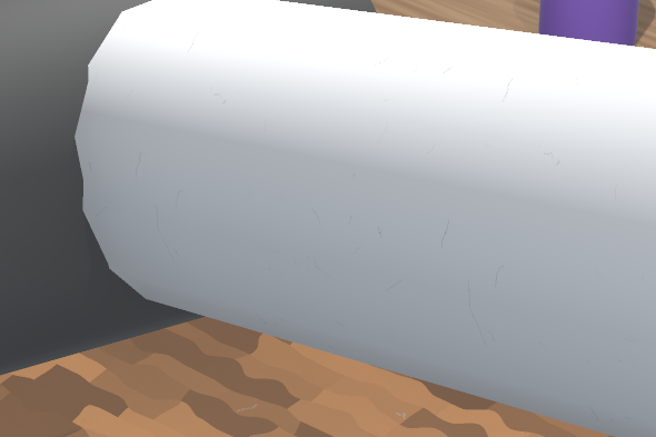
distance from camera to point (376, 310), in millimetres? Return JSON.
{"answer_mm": 515}
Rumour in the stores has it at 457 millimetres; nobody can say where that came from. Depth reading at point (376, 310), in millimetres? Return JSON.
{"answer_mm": 515}
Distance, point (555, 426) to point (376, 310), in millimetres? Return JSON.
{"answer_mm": 533}
